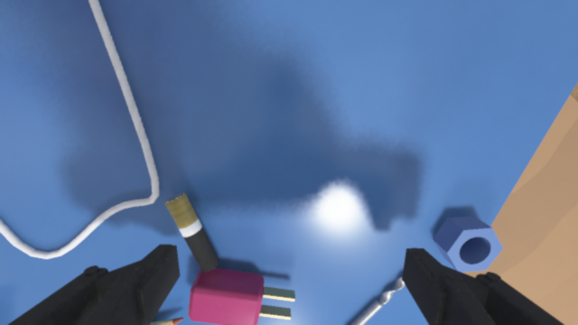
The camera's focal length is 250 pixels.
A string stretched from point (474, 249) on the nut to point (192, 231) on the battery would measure 15.5 cm.
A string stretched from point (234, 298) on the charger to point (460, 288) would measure 10 cm.
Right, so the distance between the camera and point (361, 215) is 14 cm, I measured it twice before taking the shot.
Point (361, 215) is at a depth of 14 cm.
